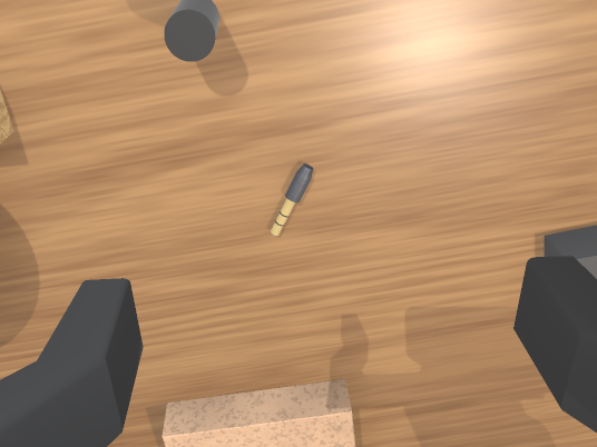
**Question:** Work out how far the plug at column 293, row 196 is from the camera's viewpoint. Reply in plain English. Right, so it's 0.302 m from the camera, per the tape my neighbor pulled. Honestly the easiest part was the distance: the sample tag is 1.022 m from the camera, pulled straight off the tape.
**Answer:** The distance between the lens and the plug at column 293, row 196 is 0.302 m.

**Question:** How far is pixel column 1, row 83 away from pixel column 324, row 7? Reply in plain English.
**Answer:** As the crow flies, pixel column 1, row 83 to pixel column 324, row 7 is 0.154 m.

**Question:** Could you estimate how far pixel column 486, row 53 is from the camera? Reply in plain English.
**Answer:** The distance from the camera to pixel column 486, row 53 is 0.284 m.

